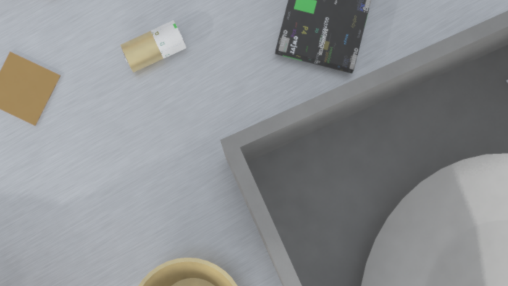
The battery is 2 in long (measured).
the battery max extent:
2 in
